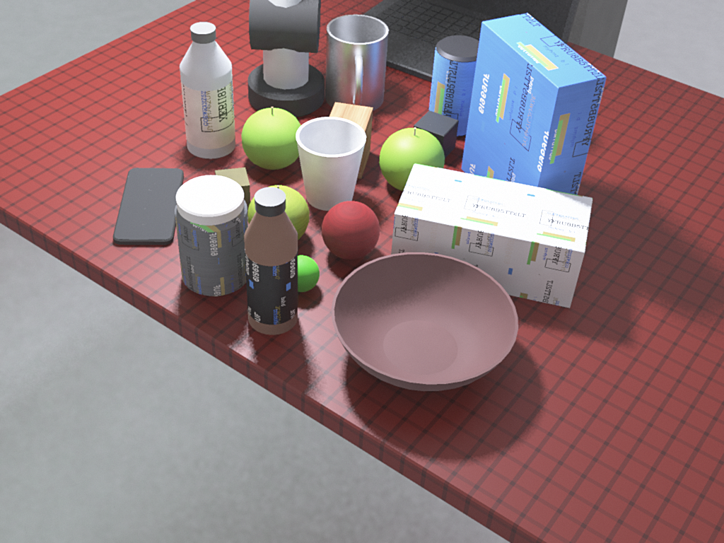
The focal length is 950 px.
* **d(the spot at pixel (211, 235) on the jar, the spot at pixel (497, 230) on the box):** 11.9 inches
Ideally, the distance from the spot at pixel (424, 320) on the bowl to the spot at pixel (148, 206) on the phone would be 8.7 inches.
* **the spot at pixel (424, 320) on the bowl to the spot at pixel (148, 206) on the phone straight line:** 14.5 inches
